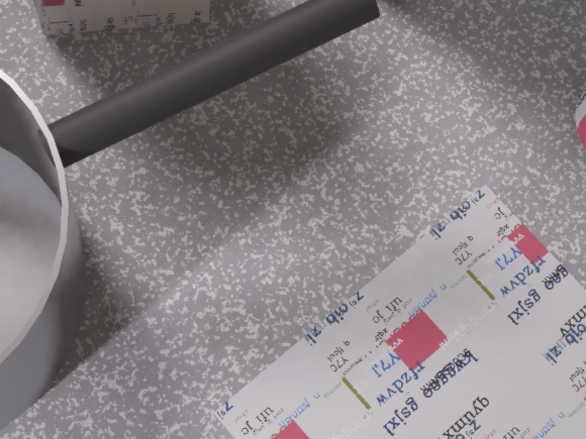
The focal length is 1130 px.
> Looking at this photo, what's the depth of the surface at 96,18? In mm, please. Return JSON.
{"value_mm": 667}
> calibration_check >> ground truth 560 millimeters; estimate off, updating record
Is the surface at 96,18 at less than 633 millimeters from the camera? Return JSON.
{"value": true}
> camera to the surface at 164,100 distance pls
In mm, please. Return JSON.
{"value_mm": 450}
